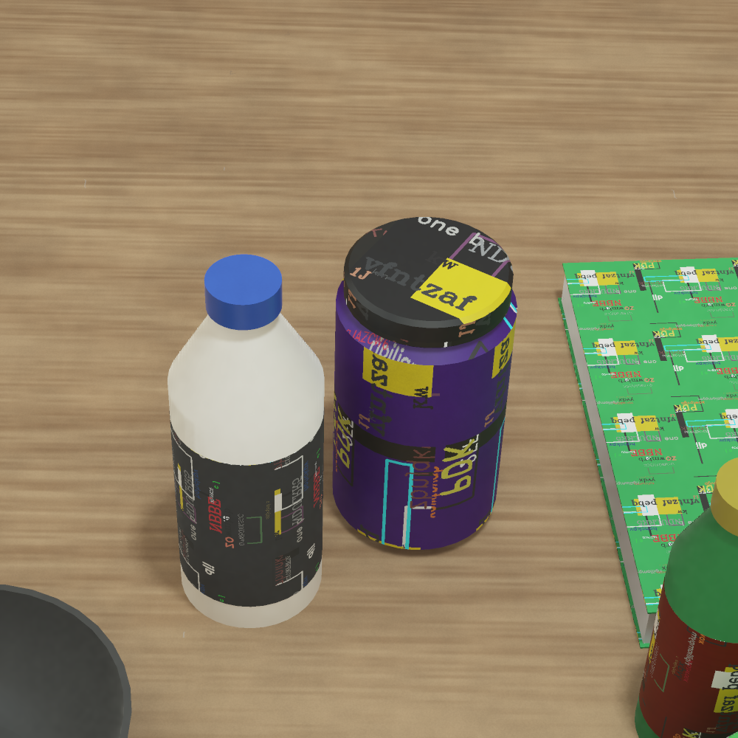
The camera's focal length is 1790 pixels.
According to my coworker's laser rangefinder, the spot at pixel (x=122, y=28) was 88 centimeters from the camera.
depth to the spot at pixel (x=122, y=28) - 88 centimeters
